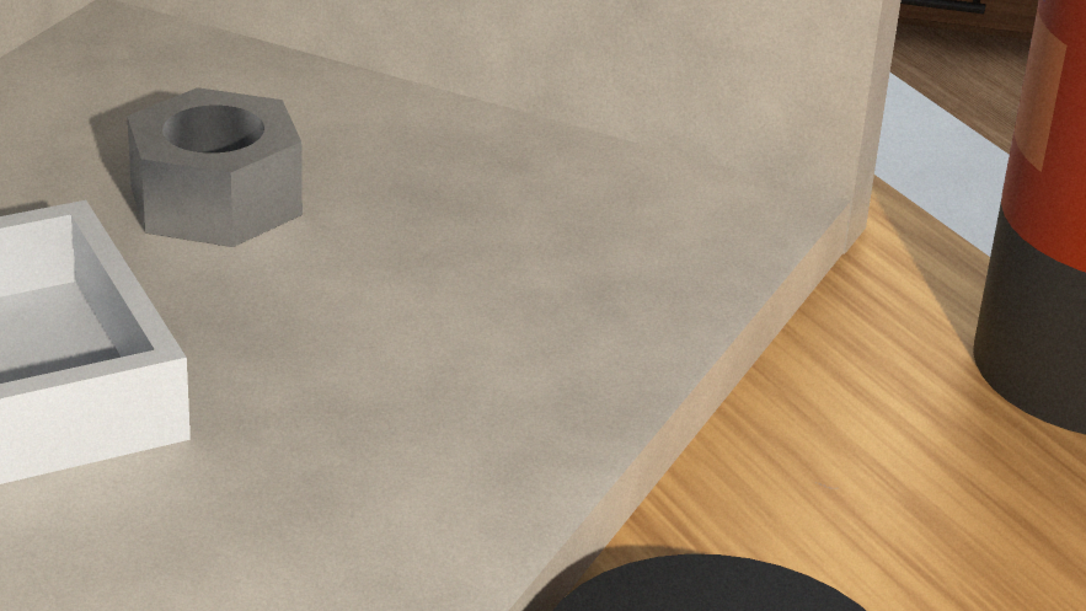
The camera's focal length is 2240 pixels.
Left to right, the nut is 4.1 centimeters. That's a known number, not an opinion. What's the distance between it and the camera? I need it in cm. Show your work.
Real span = 4.1 cm, as given
Opposite edges: (130, 170), (301, 164)
Apparent span = √((301 - 130)² + (170 - 164)²) = 171 px
Distance = focal length × real span / apparent span = 2240 × 4.1 / 171 = 53.7 cm
